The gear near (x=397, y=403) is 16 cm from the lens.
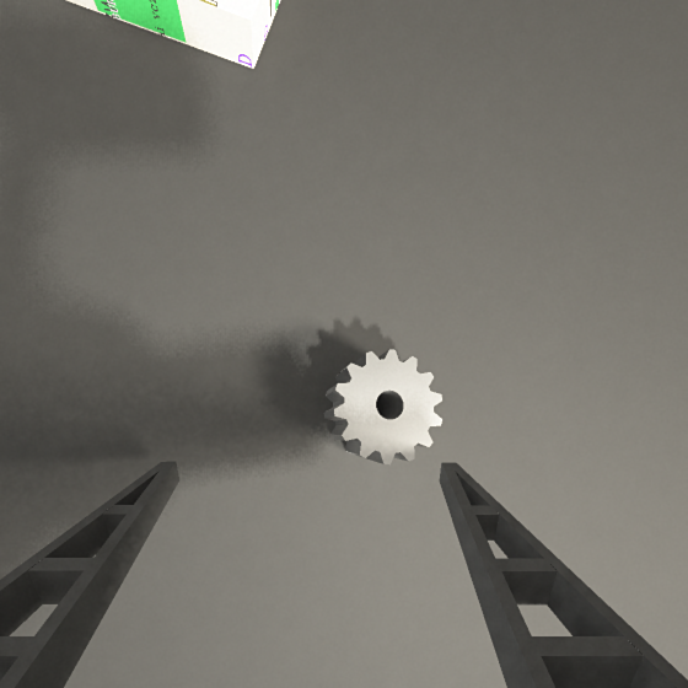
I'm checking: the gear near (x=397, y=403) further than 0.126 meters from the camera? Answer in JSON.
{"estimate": true}
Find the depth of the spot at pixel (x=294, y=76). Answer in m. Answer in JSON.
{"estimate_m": 0.216}
